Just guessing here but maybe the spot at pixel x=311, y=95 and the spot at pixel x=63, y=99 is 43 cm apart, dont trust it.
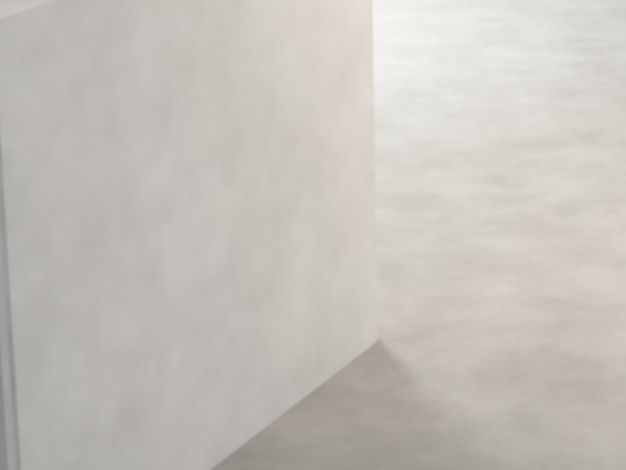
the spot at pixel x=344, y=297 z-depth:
153 cm
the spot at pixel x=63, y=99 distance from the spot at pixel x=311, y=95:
30 cm
